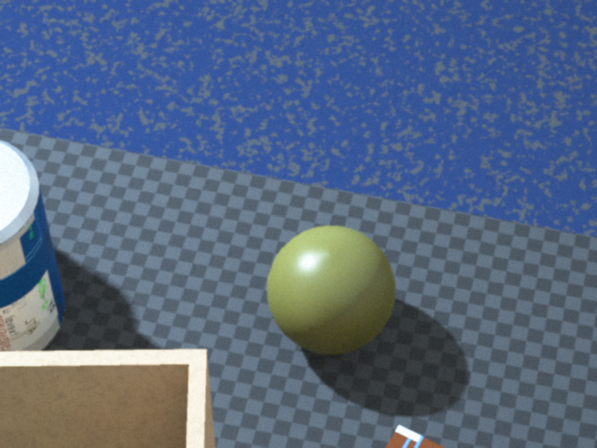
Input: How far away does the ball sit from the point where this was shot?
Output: 75.7 cm
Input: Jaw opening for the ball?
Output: 6.5 cm
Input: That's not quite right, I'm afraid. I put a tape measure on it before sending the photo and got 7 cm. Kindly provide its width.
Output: 7 cm
